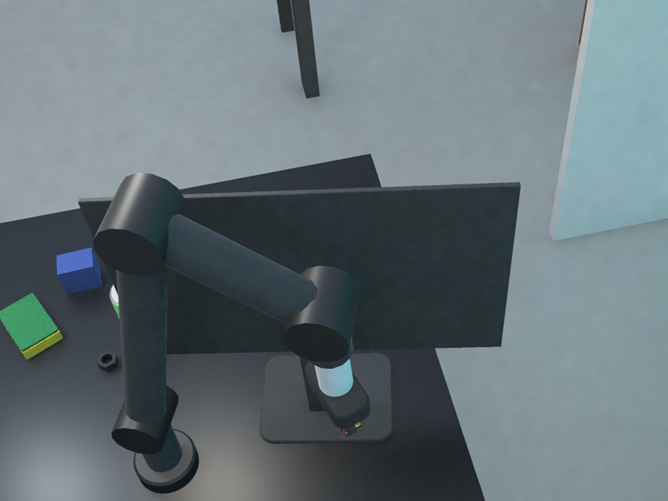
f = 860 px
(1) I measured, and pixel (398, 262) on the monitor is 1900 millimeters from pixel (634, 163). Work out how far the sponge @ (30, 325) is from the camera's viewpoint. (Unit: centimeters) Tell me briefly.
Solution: 214.6 cm.
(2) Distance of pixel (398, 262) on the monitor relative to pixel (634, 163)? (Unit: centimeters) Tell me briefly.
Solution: That's given as 190 cm.
